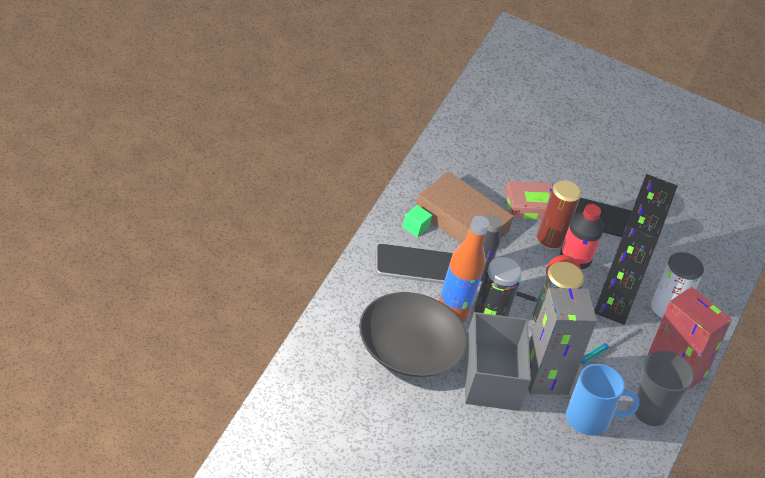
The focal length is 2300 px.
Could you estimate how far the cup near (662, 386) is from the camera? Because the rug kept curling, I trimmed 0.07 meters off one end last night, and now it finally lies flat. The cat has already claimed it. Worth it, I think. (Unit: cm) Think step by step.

Real size ≈ 8.1 cm
Edges: (641, 375), (680, 401)
Size in pixels = √((680 - 641)² + (401 - 375)²) = 47 px
Depth = focal length × real size / size in pixels = 2300 × 8.1 / 47 = 396.4 cm
